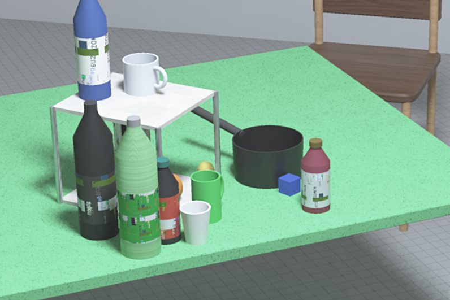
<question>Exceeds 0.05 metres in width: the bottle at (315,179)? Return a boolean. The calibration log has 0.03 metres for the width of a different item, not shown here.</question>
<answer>true</answer>
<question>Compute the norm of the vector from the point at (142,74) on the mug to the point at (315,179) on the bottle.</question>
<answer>0.46 metres</answer>
